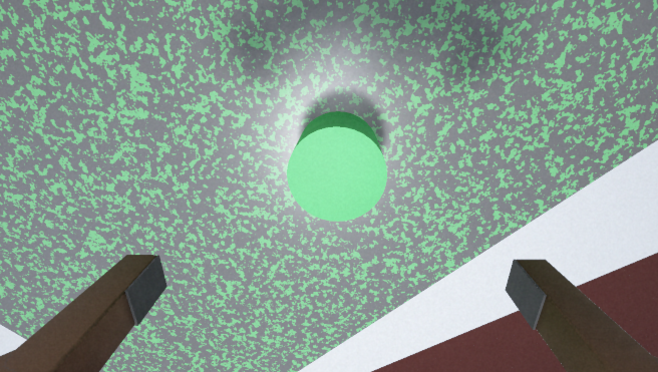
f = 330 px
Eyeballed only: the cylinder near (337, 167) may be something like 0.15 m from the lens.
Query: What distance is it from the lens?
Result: Roughly 0.174 m
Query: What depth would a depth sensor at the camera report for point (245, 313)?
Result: Roughly 0.272 m
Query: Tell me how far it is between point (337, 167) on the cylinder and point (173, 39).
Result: Roughly 0.121 m
